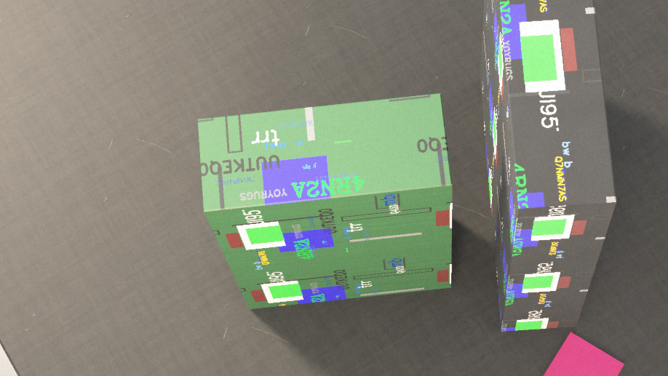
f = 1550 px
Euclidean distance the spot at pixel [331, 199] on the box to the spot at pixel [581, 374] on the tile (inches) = 11.6
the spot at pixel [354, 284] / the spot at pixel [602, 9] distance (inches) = 12.3
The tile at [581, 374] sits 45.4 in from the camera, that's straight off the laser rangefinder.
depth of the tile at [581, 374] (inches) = 45.4
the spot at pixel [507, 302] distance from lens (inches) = 42.9
